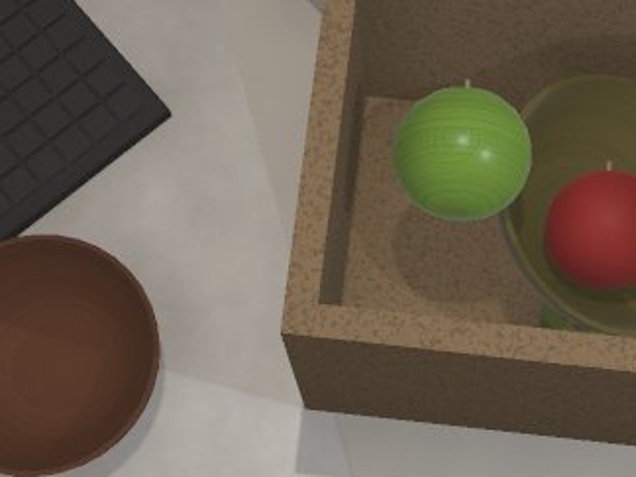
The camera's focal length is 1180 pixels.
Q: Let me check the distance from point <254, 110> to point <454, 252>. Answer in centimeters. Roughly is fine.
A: 15 centimeters.
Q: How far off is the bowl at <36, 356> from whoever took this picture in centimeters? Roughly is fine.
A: 66 centimeters.
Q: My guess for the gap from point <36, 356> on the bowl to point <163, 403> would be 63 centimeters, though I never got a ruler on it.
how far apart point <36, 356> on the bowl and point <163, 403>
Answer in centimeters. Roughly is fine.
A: 8 centimeters.
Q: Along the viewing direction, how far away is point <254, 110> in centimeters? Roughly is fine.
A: 70 centimeters.
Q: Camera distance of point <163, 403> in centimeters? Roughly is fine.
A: 66 centimeters.
